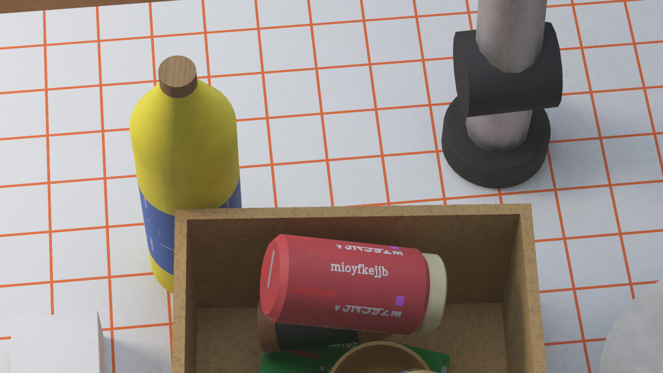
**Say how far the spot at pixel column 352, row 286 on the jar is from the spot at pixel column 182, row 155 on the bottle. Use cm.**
17 centimetres

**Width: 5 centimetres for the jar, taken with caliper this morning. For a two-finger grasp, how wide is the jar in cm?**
The answer is 5 centimetres.

